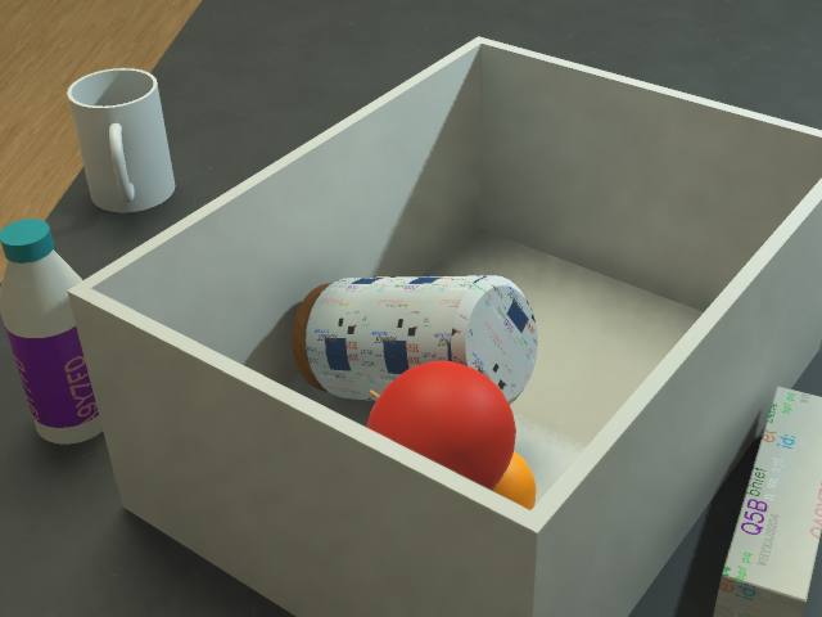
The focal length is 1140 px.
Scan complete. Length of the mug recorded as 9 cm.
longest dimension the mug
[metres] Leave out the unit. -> 0.09
